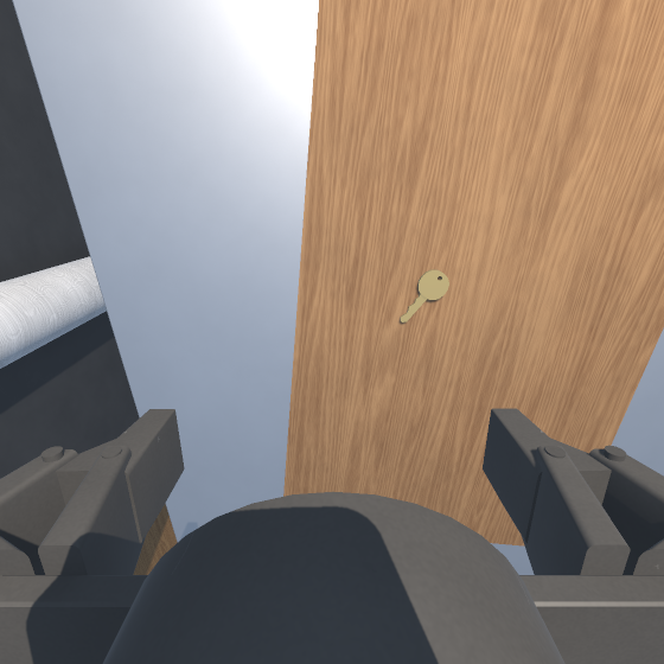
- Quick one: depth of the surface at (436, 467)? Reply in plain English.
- Along the camera's viewing axis, the surface at (436, 467) is 40.8 cm out.
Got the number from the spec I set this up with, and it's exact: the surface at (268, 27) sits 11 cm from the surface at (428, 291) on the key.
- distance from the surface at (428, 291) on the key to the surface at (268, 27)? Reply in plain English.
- The Euclidean distance from the surface at (428, 291) on the key to the surface at (268, 27) measures 11 cm.
